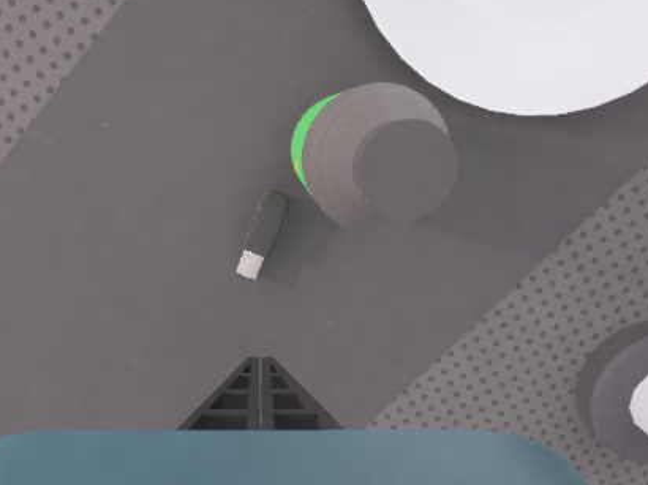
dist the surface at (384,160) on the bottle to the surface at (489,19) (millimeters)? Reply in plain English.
Close to 182 mm.
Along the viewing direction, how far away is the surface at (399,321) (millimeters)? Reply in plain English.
It's about 351 mm away.
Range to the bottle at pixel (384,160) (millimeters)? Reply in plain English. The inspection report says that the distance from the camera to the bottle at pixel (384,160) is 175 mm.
175 mm, going by the figure you gave.
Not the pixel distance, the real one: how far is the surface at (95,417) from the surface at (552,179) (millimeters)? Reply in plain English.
It comes to 313 mm.
